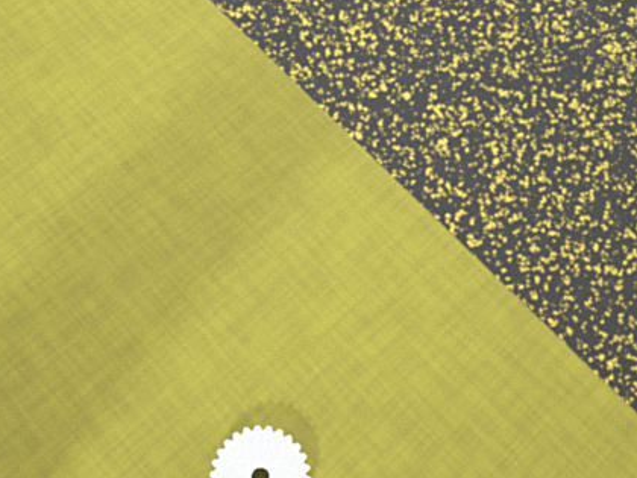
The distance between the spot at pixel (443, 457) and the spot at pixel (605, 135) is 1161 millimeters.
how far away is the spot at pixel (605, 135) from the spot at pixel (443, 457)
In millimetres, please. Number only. 1161
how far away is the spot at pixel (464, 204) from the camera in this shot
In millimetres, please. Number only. 1251
